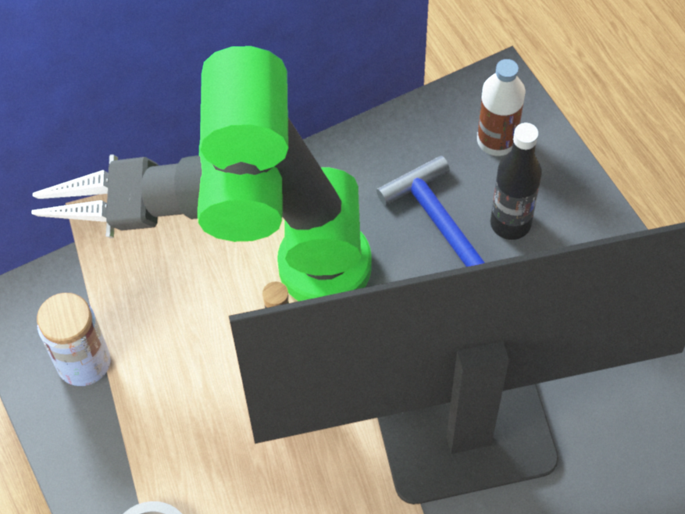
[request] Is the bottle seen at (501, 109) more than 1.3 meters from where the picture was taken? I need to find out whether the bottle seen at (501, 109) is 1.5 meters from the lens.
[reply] Yes
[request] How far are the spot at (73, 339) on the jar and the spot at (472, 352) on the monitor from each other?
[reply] 0.52 meters
